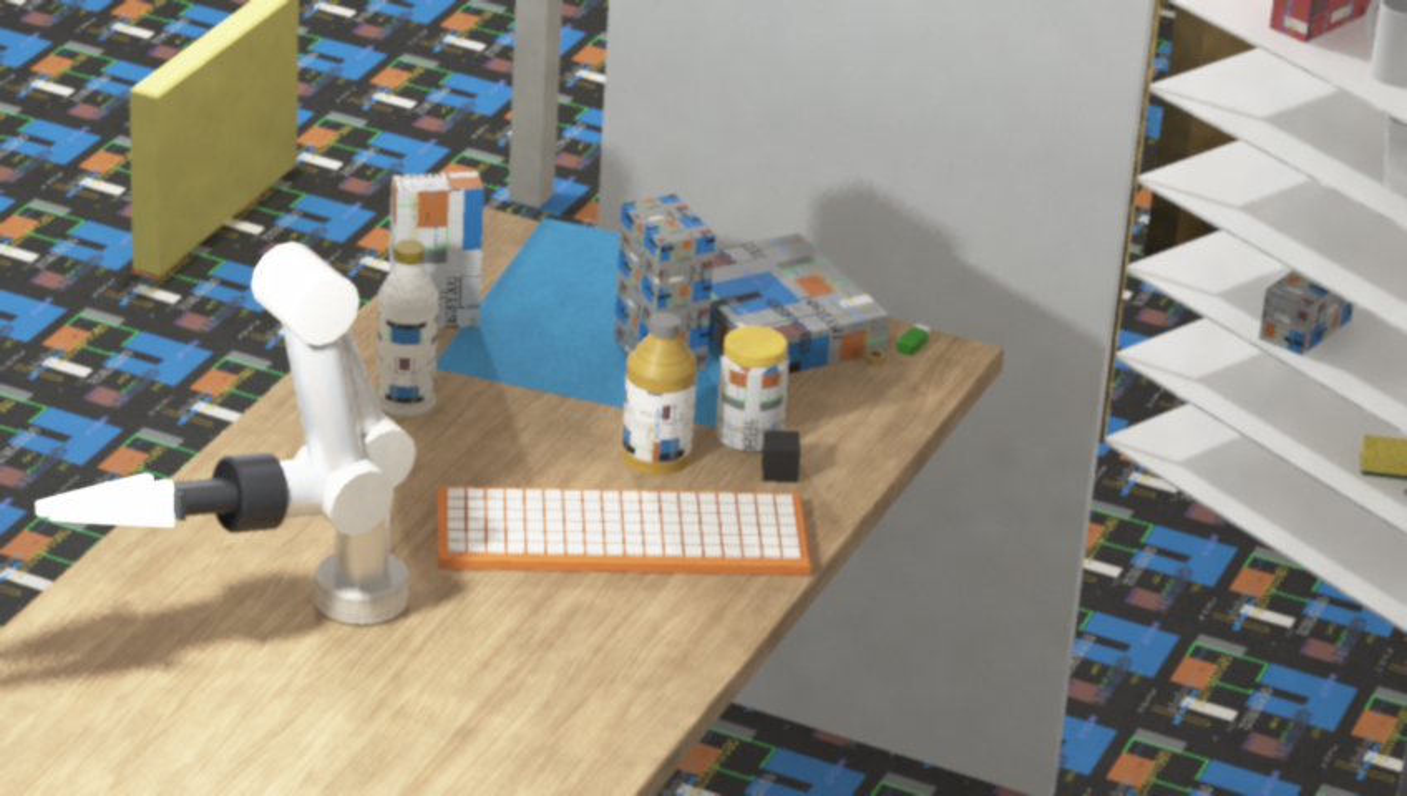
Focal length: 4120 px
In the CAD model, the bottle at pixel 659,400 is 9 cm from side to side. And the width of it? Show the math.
True size ≈ 9.0 cm (given)
So the width is 9.0 cm.
